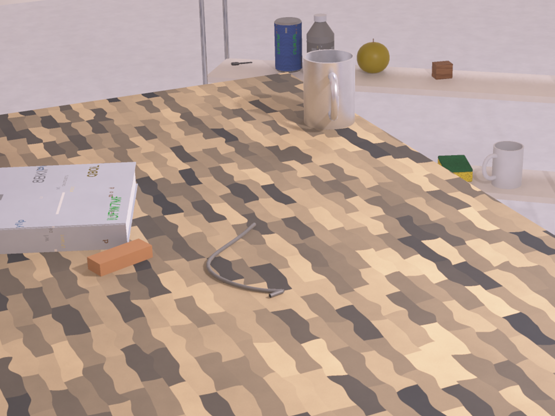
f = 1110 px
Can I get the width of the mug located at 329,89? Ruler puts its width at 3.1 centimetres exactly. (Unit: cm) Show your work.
Physical size: about 3.1 cm, as given
There's nothing to calculate: the width is 3.1 cm.
